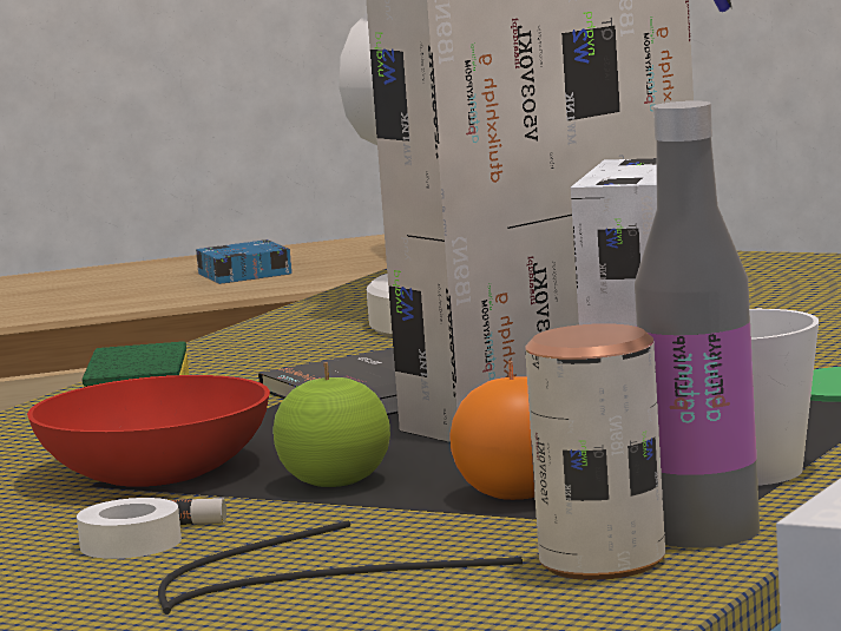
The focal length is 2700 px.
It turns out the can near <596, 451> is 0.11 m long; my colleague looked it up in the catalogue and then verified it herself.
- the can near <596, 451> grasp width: 0.05 m
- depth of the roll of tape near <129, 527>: 1.24 m
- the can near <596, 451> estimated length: 0.11 m
